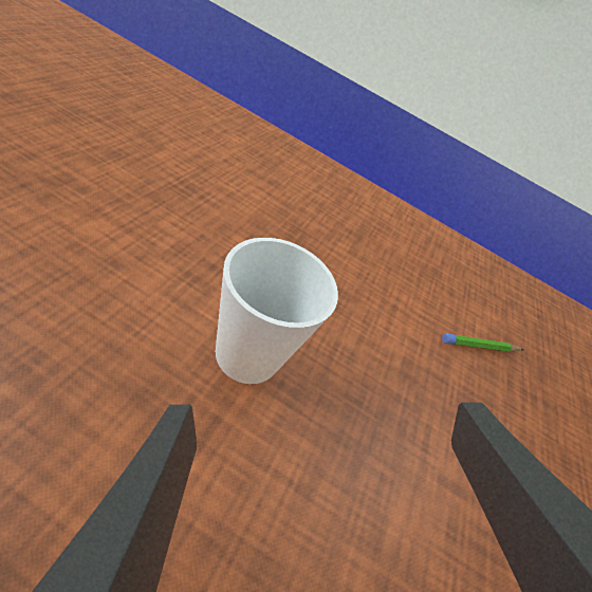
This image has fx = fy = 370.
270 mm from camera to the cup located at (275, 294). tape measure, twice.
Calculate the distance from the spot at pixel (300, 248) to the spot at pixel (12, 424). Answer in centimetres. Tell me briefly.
Going straight from the spot at pixel (300, 248) to the spot at pixel (12, 424) covers 19.3 cm.

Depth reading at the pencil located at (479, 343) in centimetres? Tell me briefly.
Seen from the camera, the pencil located at (479, 343) lies at a depth of 37.1 cm.

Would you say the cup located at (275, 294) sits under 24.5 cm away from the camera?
No.

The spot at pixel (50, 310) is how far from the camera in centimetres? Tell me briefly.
Along the camera's viewing axis, the spot at pixel (50, 310) is 25.1 cm out.

